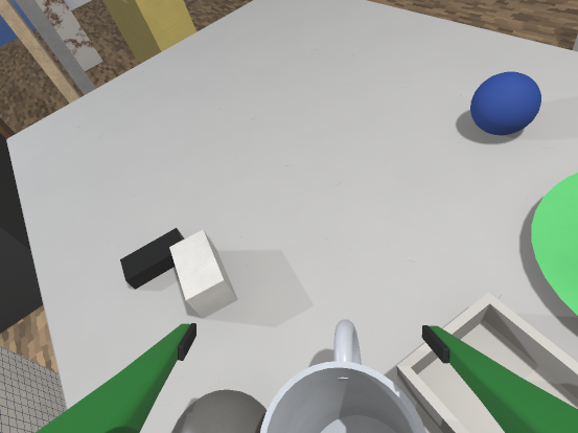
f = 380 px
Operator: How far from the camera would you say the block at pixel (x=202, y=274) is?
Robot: 31.4cm
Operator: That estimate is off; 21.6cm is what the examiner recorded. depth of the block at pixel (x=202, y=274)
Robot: 21.6cm
